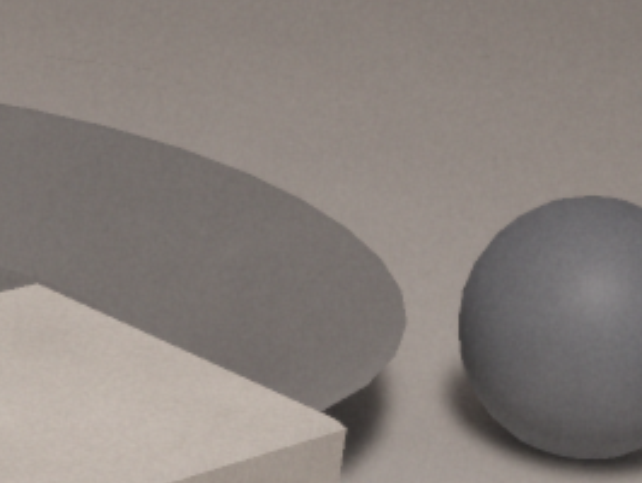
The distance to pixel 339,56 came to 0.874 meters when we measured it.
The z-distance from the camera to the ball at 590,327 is 0.589 meters.
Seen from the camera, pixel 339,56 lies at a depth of 0.874 meters.
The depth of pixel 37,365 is 0.454 meters.
